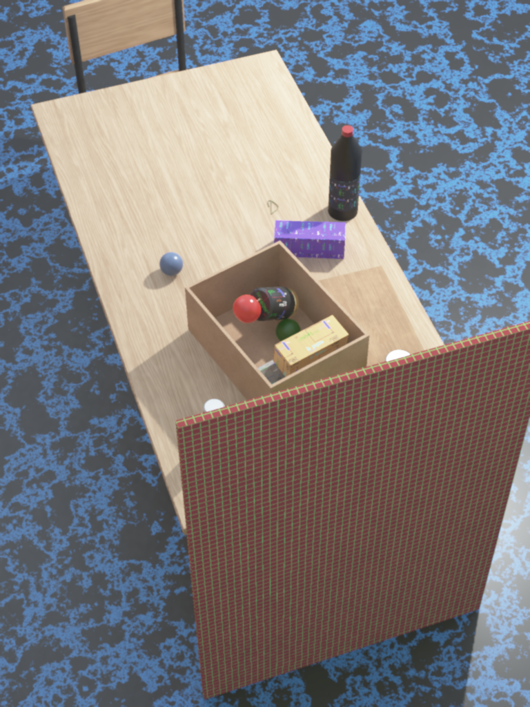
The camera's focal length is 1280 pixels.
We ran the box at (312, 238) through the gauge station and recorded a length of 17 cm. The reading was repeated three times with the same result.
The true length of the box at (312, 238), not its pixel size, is 17 cm.
